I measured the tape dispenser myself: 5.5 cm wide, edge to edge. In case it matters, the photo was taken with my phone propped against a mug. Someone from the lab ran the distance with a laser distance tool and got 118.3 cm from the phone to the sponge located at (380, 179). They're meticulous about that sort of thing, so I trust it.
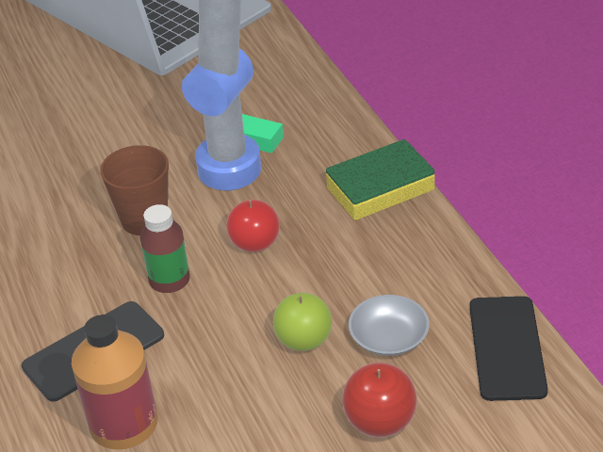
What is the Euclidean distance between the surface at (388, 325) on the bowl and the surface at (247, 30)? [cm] 49.1
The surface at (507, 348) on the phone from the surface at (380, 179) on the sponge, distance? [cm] 22.7
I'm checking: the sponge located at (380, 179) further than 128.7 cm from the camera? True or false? false
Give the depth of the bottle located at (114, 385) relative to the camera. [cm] 94.5
